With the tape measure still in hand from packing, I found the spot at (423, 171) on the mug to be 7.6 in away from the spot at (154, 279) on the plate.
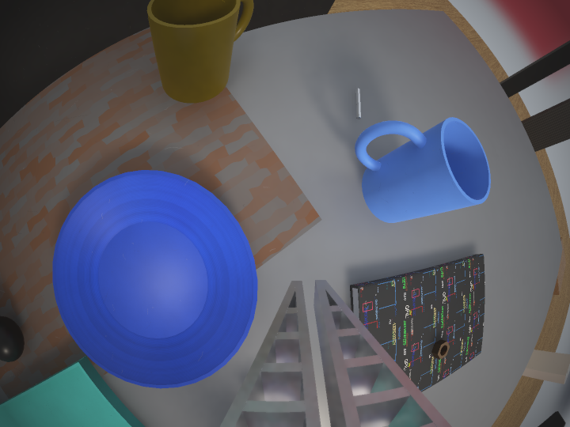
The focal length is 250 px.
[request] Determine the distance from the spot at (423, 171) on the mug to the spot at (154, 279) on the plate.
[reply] 7.6 in
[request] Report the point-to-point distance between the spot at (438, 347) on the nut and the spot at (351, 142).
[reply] 8.6 in
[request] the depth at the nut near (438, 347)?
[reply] 7.4 in
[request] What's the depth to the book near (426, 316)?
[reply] 7.8 in
